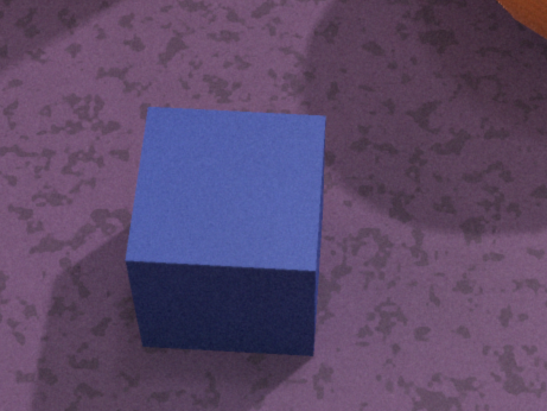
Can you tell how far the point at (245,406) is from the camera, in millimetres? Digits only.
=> 209
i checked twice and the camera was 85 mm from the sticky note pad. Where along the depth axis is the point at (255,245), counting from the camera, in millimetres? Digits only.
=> 194
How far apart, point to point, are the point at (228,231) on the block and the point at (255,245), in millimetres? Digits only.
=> 4
